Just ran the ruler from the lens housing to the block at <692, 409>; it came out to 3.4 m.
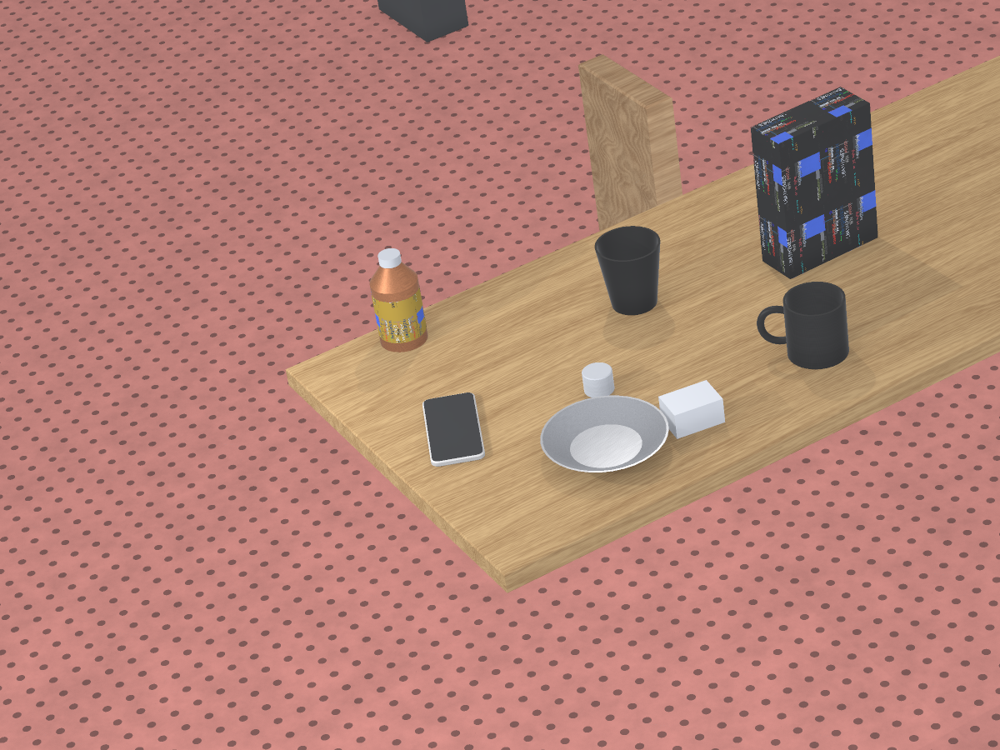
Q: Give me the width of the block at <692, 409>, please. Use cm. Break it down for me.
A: Distance = 340.0 cm (from the question)
Endpoints: (666, 418), (721, 398)
Size in the image = √((721 − 666)² + (418 − 398)²) = 59 px
Focal length ≈ 2720 px
Real size = distance × size in the image / focal length = 340.0 × 59 / 2720 = 7.4 cm
